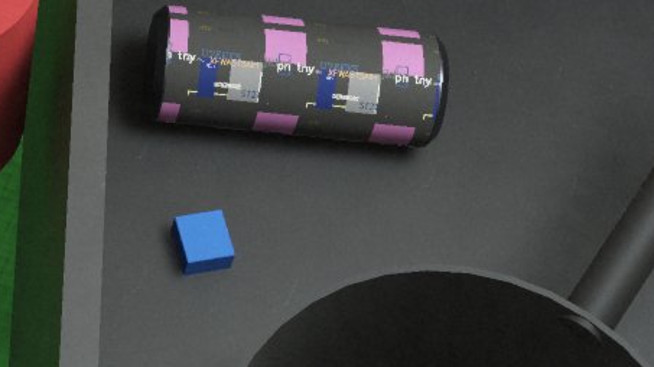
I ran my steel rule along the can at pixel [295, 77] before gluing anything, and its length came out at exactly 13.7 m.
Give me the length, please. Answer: That 13.7 m doesn't fit this picture. I'd estimate 13.7 centimetres.
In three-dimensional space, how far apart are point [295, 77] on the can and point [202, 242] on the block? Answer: About 8.4 centimetres.
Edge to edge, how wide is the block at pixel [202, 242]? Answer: About 2.5 centimetres.
